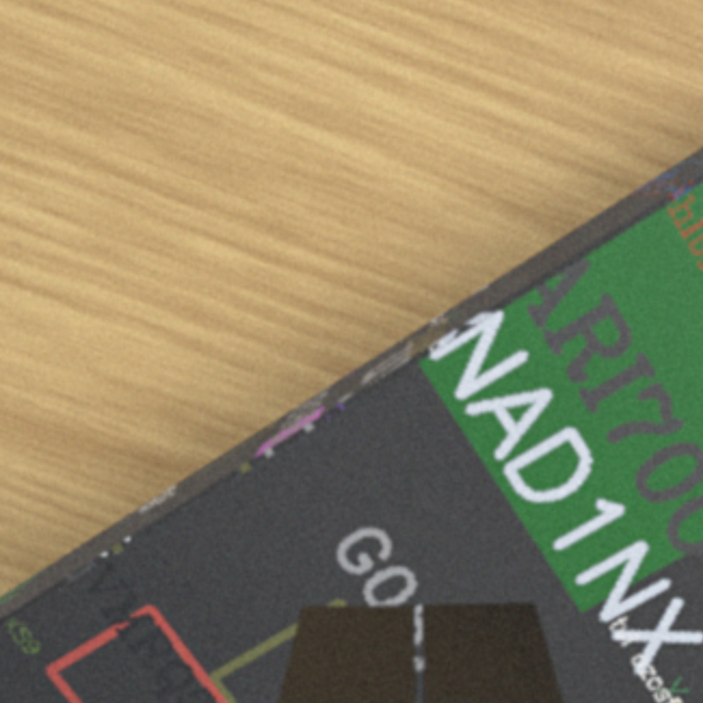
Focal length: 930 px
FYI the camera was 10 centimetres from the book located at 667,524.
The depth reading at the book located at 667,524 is 10 centimetres.
